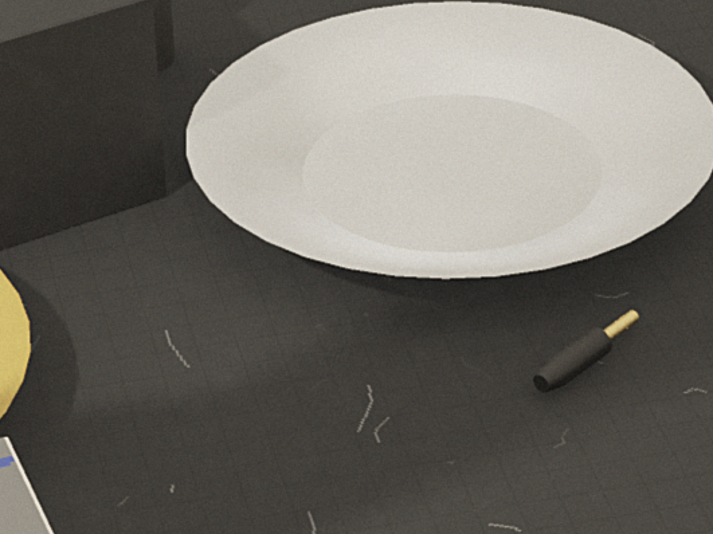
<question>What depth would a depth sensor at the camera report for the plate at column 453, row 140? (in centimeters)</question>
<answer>about 101.2 centimetres</answer>
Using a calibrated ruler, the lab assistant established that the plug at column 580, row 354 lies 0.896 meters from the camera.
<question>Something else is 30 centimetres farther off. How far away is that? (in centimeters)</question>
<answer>119.6 centimetres</answer>
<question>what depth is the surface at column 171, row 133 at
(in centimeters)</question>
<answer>about 102.9 centimetres</answer>
